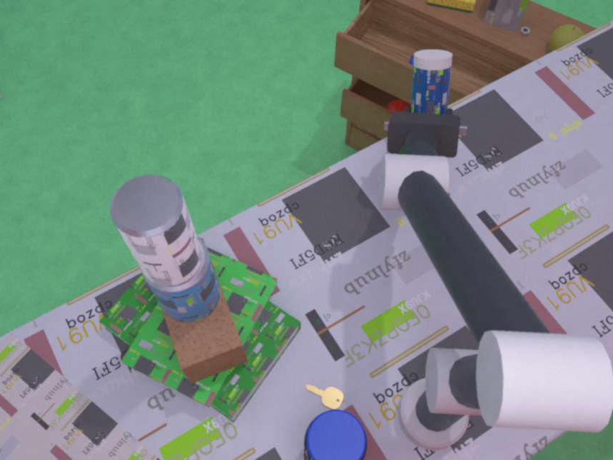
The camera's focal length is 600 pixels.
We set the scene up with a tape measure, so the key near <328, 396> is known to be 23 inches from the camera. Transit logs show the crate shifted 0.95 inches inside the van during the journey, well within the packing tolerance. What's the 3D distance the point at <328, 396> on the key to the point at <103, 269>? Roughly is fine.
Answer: 34 inches
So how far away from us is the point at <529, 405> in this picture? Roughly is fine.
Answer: 11 inches
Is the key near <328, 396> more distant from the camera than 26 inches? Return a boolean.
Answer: false
